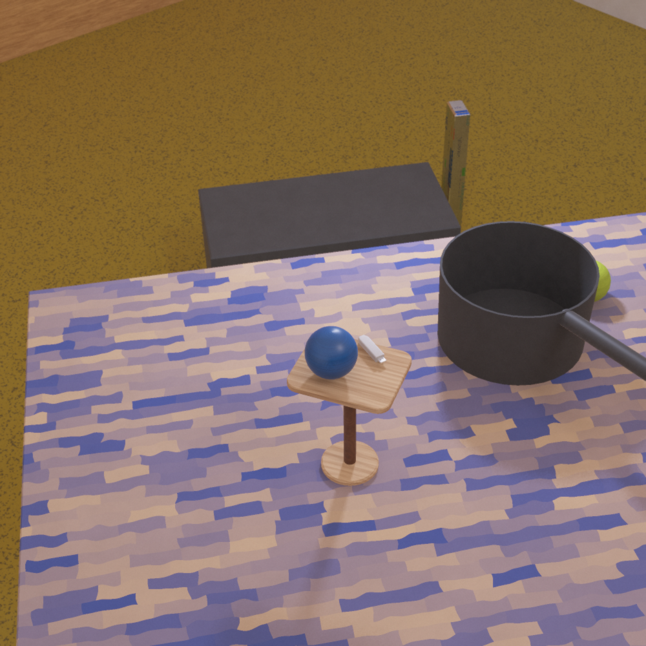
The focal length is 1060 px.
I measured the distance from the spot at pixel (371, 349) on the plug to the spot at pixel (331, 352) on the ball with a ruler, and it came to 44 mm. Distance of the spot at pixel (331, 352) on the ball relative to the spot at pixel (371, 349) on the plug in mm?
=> 44 millimetres.
